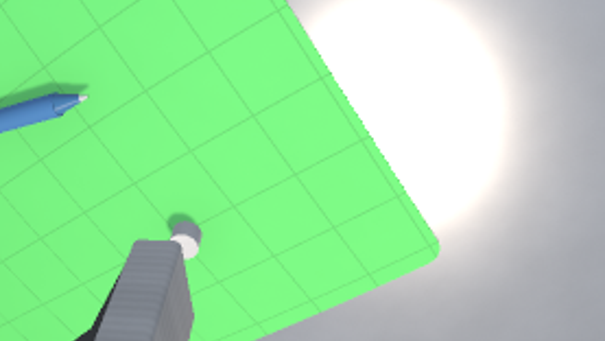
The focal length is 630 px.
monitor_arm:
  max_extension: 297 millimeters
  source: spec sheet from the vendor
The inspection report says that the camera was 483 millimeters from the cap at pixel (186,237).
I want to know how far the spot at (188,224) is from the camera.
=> 495 millimeters from the camera.
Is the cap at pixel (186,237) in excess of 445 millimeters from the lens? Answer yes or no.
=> yes
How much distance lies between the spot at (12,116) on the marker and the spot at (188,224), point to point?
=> I get 160 millimeters.
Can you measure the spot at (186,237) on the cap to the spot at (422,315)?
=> I get 218 millimeters.
